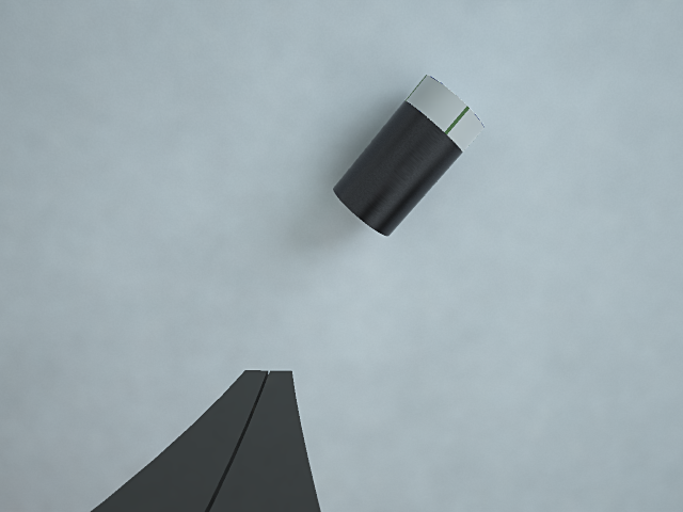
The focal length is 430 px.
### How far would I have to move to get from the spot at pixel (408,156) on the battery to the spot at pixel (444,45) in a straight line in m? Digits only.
0.058

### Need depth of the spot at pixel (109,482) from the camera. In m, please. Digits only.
0.271

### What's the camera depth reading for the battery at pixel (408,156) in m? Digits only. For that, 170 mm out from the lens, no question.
0.17

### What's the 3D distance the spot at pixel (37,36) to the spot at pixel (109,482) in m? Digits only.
0.242

